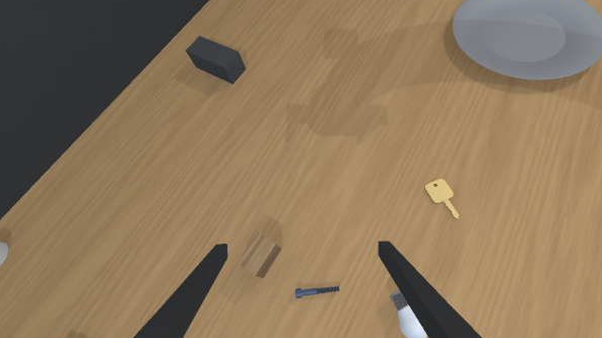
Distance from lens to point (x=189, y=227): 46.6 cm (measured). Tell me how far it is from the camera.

It's 46.6 cm away.

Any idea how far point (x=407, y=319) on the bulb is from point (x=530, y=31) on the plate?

Straight line: 54.5 cm.

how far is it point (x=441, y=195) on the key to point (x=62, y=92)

79.1 cm

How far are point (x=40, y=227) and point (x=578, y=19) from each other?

Straight line: 101.3 cm.

